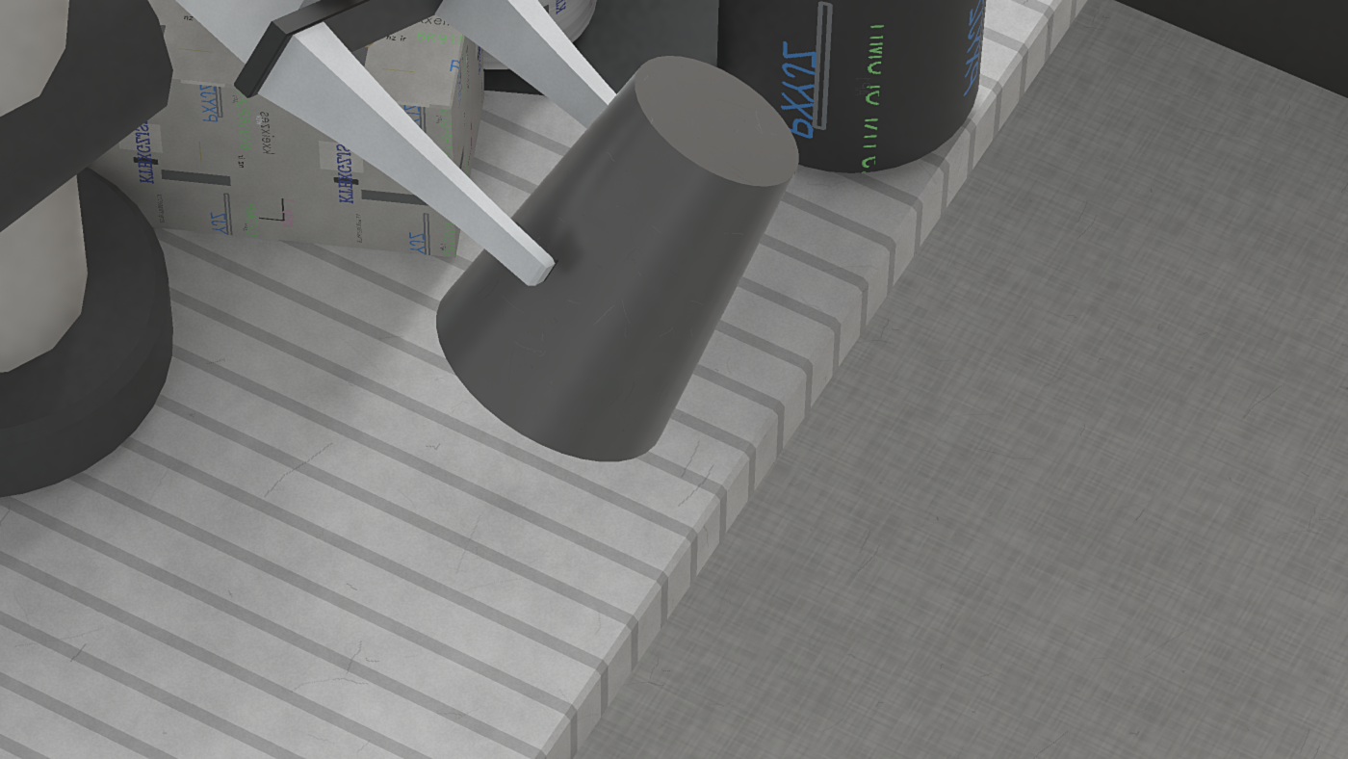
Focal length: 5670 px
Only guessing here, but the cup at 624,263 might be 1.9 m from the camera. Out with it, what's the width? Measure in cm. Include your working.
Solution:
Distance ≈ 148.5 cm
Endpoints: (542, 182), (714, 330)
Apparent span = √((714 - 542)² + (330 - 182)²) = 227 px
Physical span = distance · apparent span / focal length = 148.5 · 227 / 5670 = 5.9 cm
